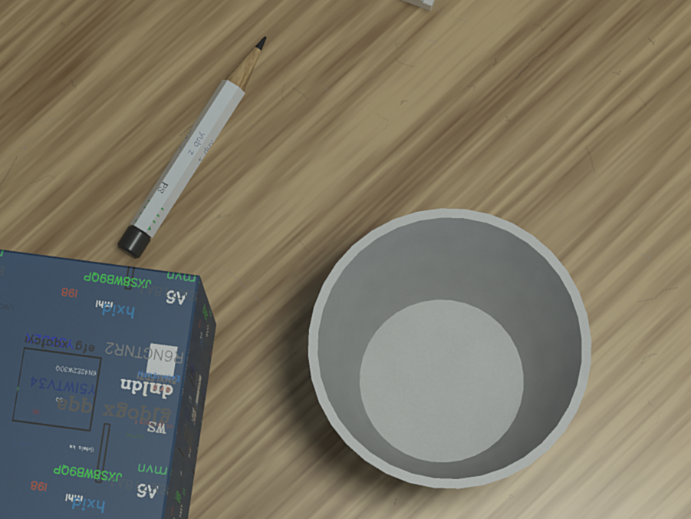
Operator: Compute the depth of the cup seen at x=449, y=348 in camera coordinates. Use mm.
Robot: 843 millimetres
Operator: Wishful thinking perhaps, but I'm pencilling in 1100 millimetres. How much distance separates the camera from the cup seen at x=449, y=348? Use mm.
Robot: 843 millimetres
